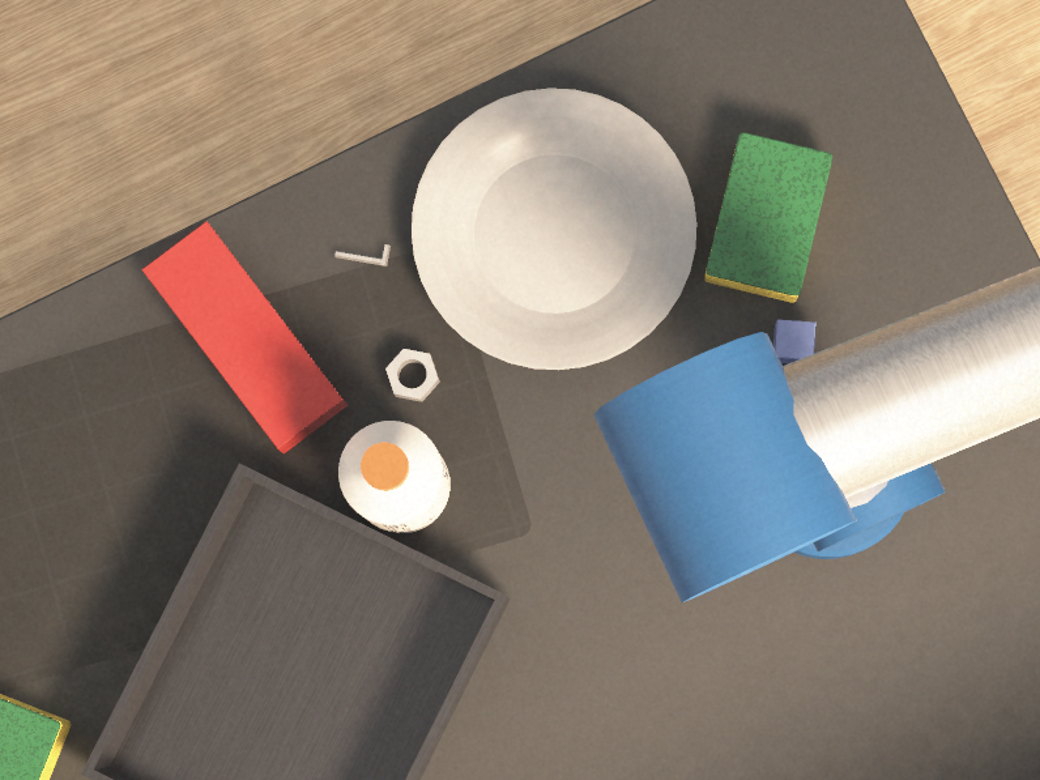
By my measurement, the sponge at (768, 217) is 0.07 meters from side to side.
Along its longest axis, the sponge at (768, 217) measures 0.11 meters.
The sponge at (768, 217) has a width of 0.07 meters.
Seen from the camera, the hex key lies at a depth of 1.86 meters.
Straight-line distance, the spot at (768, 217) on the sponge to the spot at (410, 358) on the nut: 0.28 meters.
